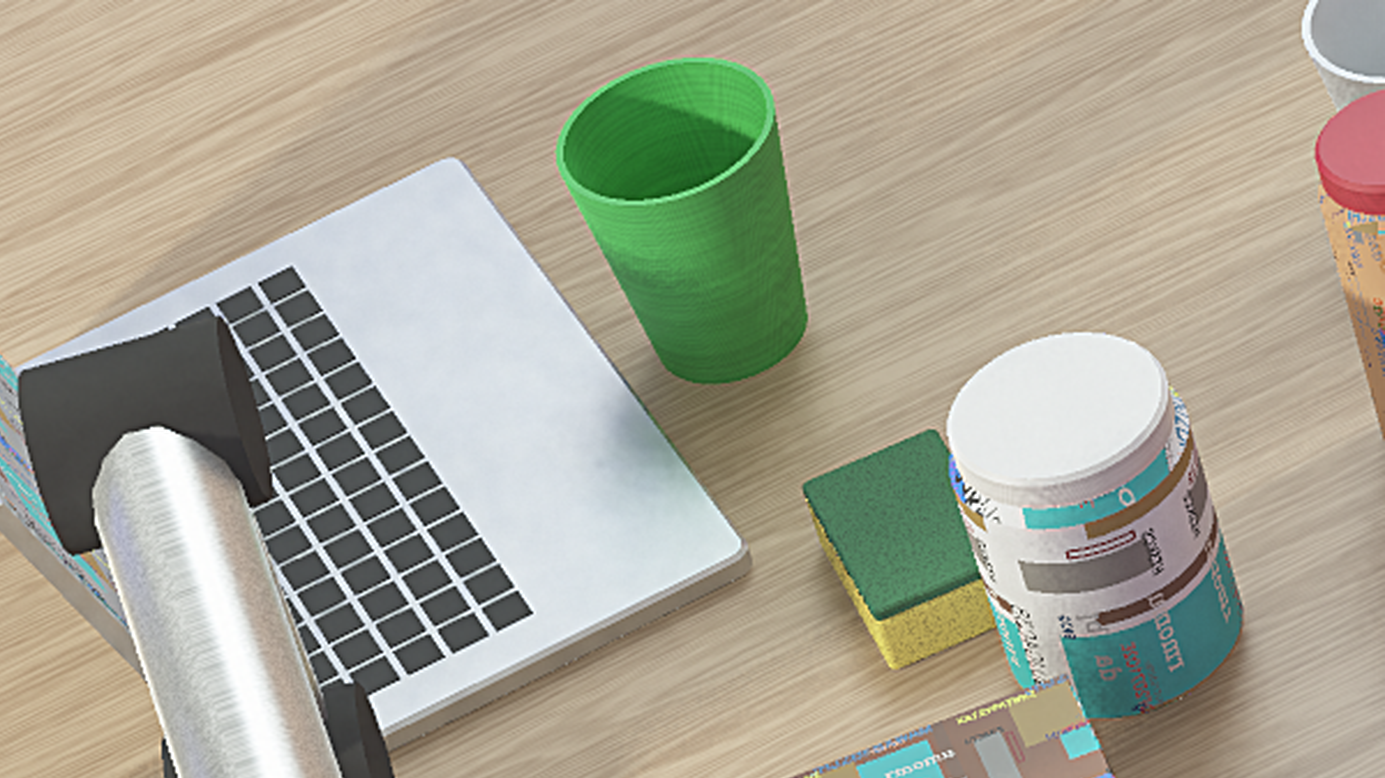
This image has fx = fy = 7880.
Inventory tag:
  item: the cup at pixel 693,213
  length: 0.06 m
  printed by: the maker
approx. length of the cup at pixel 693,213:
0.06 m
